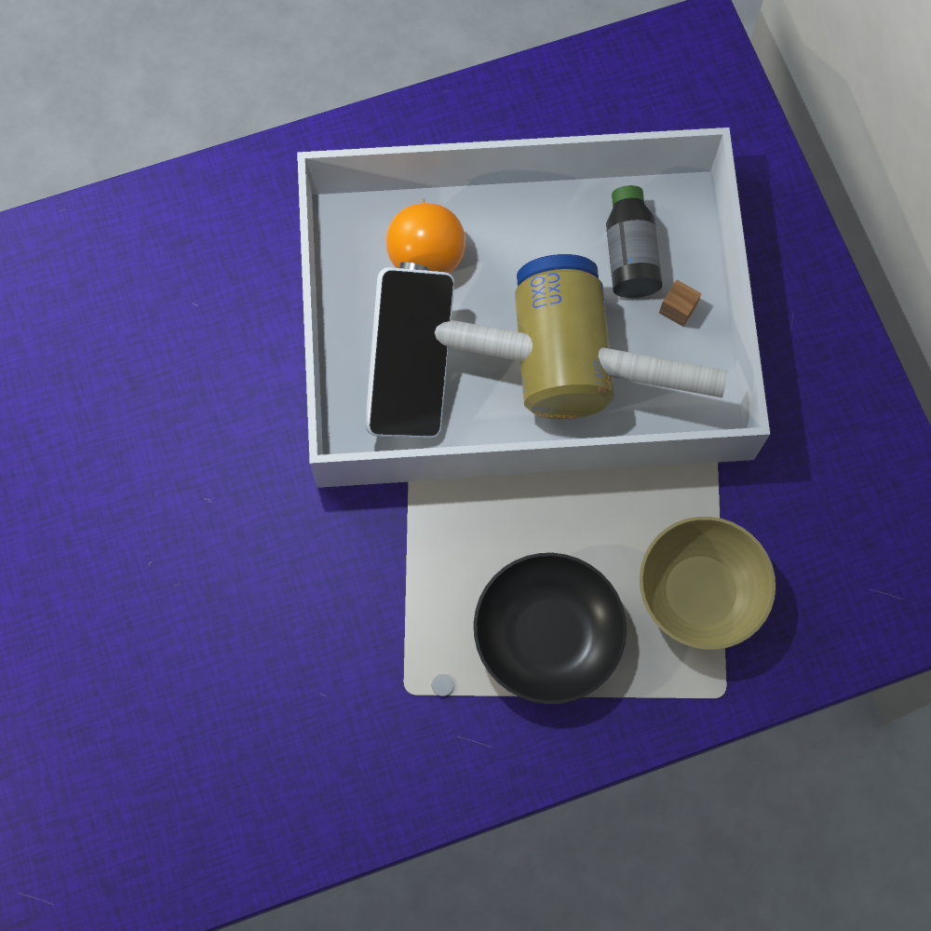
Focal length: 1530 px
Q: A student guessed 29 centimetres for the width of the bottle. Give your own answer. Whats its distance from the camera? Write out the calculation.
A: Real size ≈ 4.5 cm
Opposite edges: (608, 244), (656, 238)
Size in pixels = √((656 - 608)² + (244 - 238)²) = 48 px
Depth = focal length · real size / size in pixels = 1530 · 4.5 / 48 = 143.4 cm
